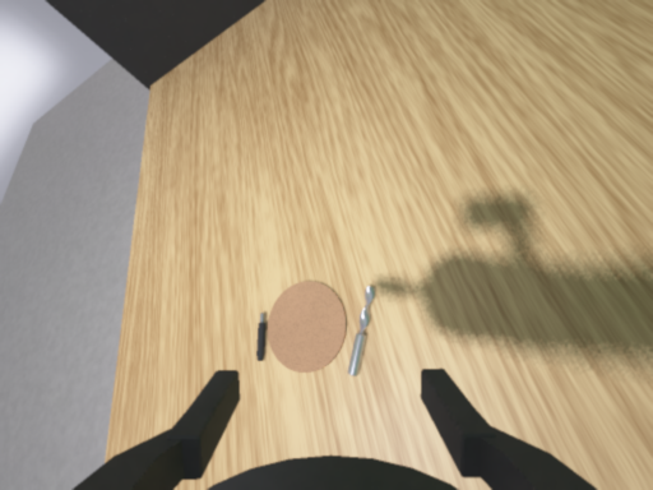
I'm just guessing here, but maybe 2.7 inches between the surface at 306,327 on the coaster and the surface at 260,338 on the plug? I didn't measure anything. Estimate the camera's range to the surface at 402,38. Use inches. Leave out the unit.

14.4

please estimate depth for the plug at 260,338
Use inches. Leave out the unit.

11.3

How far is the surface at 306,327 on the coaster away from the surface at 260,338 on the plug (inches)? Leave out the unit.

2.2

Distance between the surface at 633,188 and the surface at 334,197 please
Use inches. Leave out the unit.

10.3

